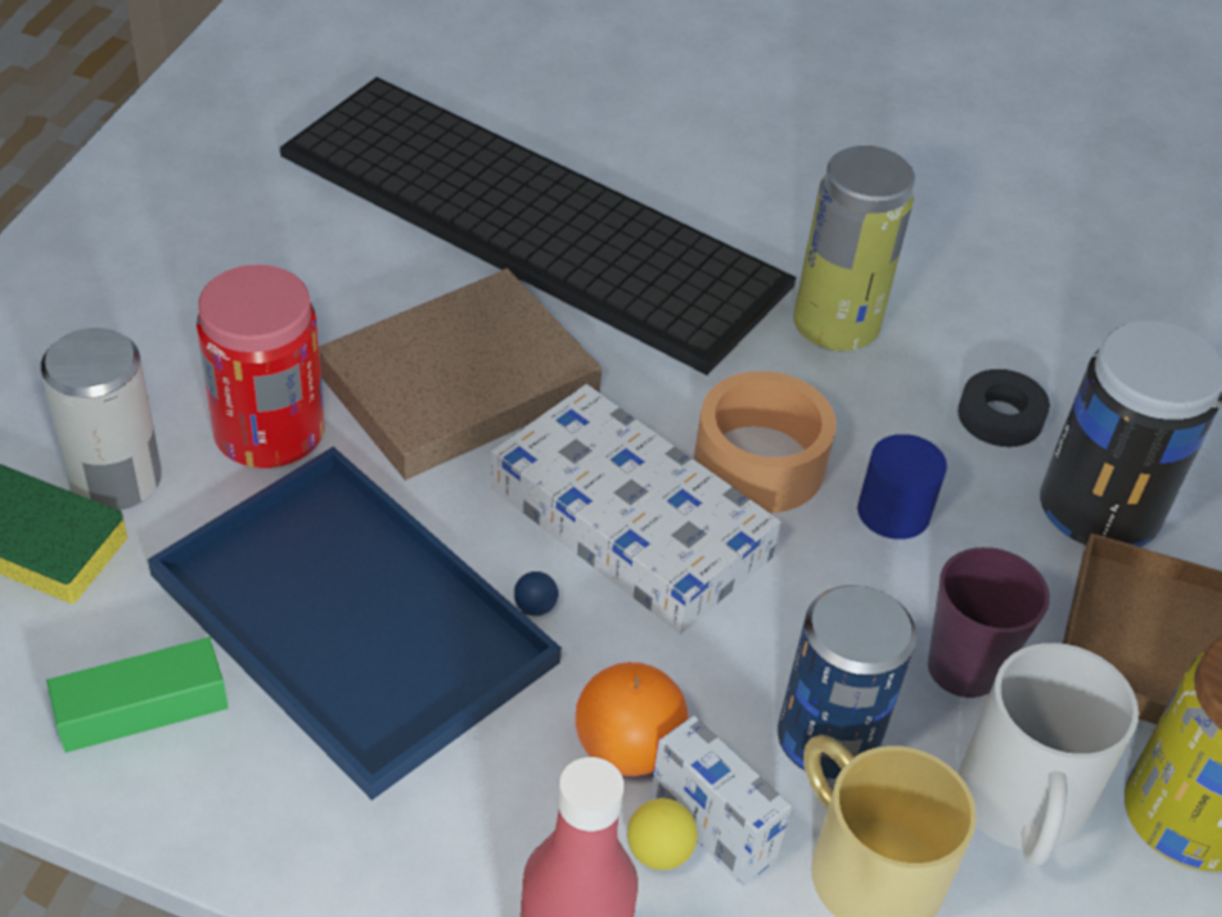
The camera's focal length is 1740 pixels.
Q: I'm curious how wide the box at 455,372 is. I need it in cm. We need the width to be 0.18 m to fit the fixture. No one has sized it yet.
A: 17.7 centimetres
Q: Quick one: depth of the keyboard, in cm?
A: 142 centimetres
